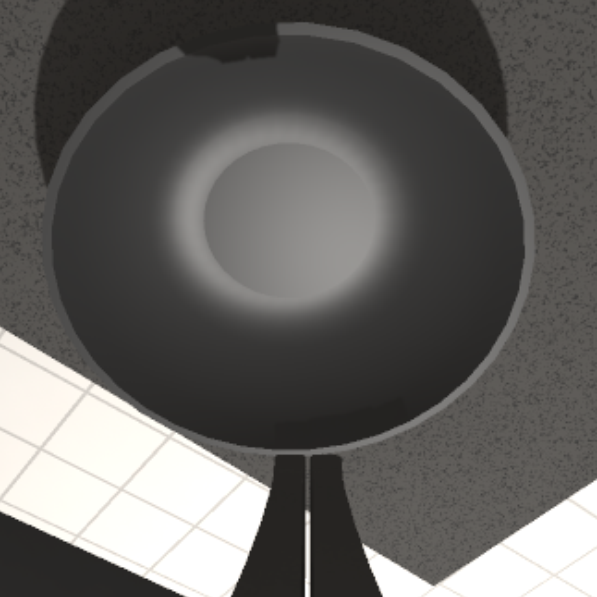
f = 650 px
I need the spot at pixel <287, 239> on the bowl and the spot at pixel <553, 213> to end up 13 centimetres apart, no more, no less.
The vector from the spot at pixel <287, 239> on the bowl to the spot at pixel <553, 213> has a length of 10 centimetres.
